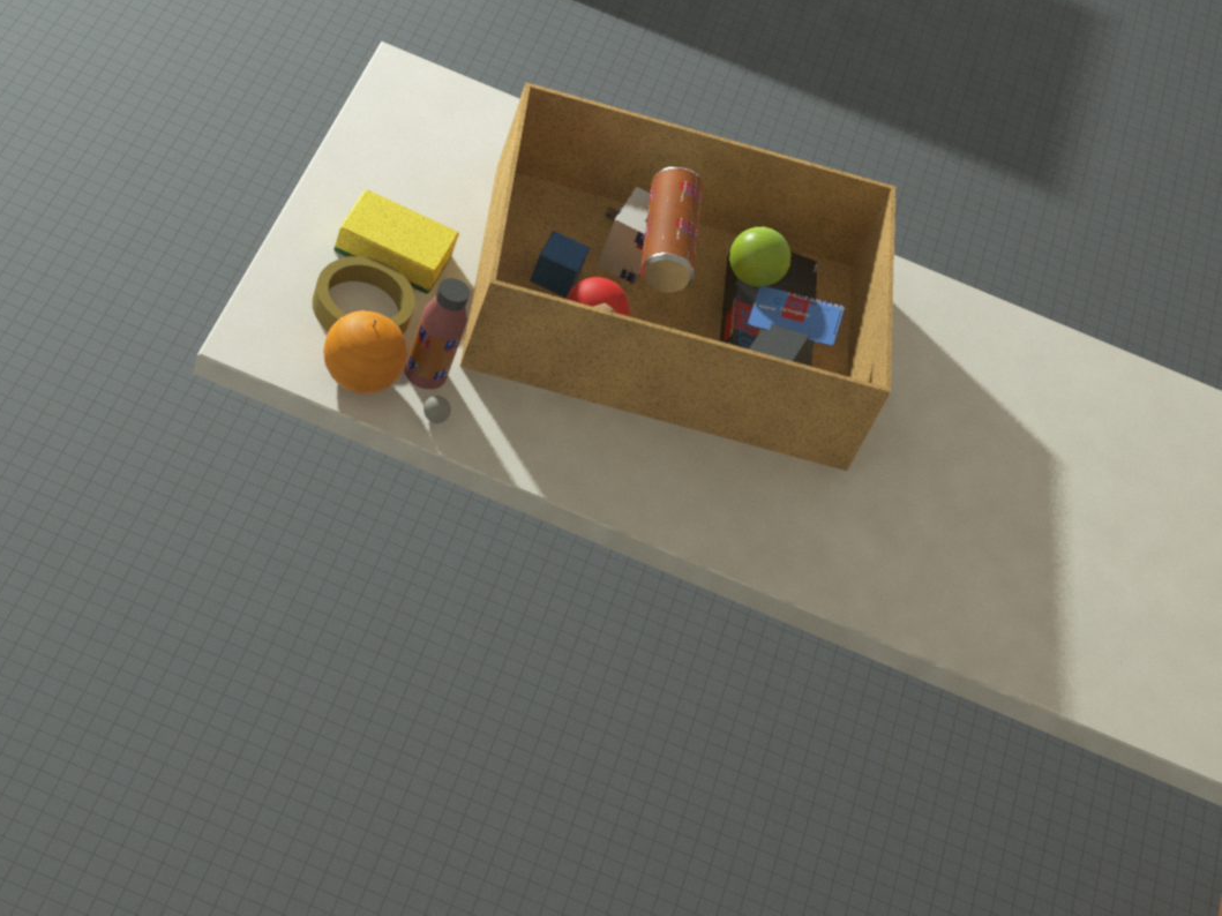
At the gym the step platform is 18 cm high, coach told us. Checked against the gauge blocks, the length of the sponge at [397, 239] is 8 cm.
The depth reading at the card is 185 cm.
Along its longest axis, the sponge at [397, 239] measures 8 cm.
